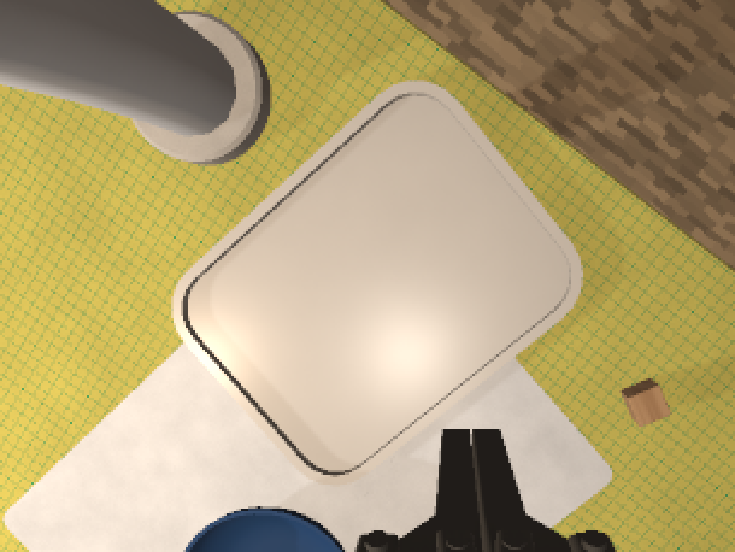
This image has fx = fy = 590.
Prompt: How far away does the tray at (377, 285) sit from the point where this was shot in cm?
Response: About 40 cm.

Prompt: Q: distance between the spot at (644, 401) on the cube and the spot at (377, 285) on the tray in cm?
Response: About 19.1 cm.

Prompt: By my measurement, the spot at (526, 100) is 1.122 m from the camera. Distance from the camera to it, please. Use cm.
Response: 112.2 cm.

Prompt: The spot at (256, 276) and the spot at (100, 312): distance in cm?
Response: About 11.9 cm.

